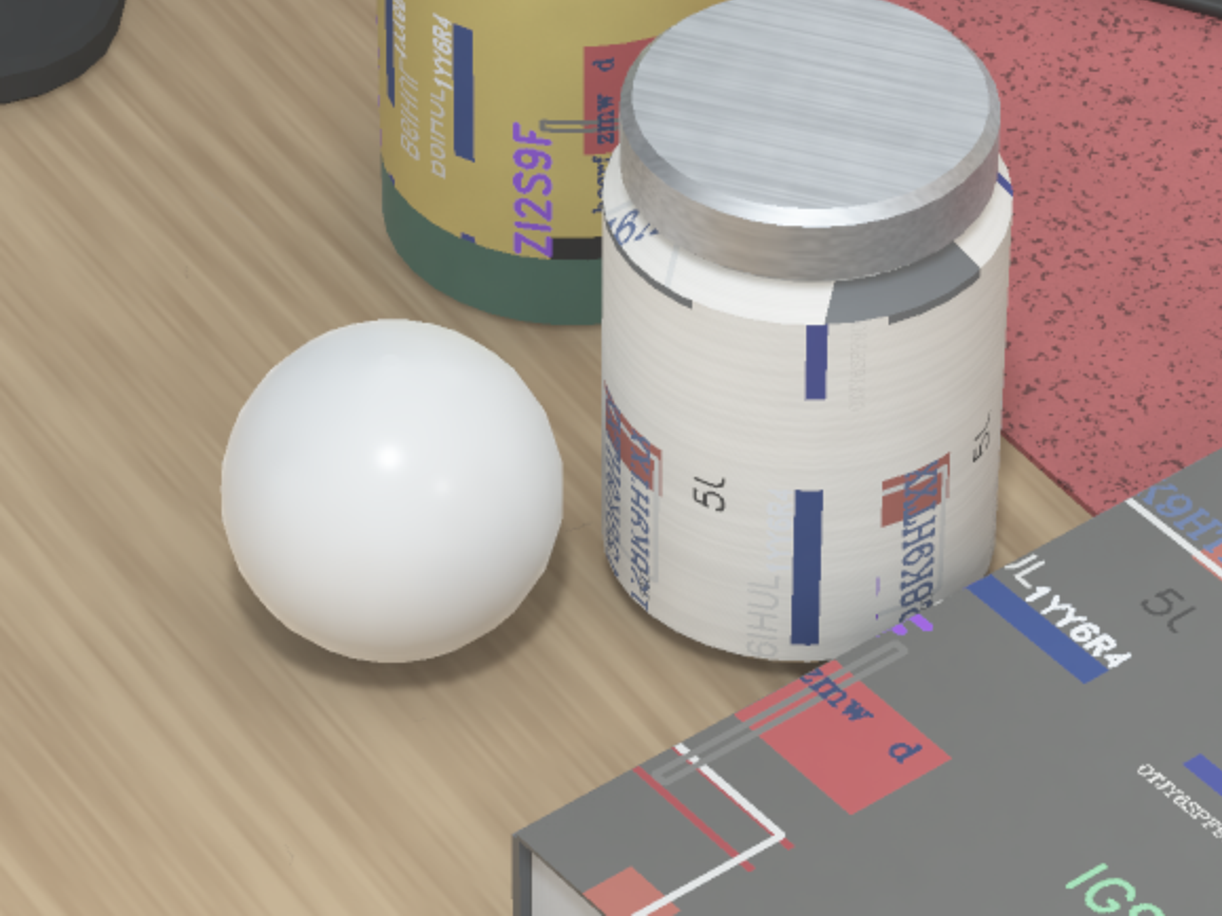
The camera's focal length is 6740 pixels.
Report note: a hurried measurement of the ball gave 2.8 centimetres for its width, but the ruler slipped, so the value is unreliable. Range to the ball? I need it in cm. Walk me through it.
Physical size ≈ 5.6 cm
Endpoints: (222, 491), (562, 491)
Size in pixels = 562 − 222 = 340 px
Depth = focal length × physical size ÷ size in pixels = 6740 × 5.6 ÷ 340 = 111.0 cm
